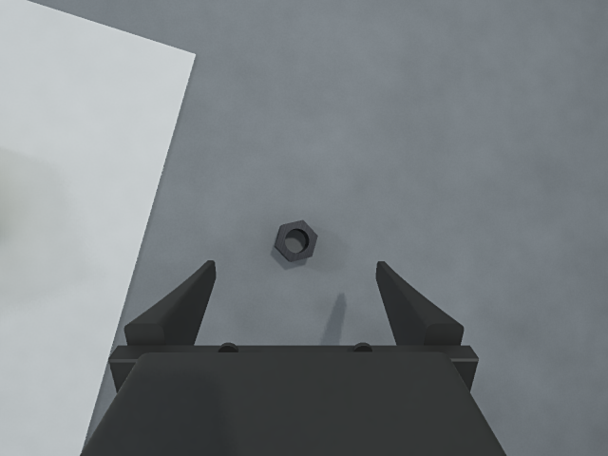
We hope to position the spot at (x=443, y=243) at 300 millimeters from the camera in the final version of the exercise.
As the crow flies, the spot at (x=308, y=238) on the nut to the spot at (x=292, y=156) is 47 millimeters.
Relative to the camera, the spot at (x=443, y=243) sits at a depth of 193 millimeters.
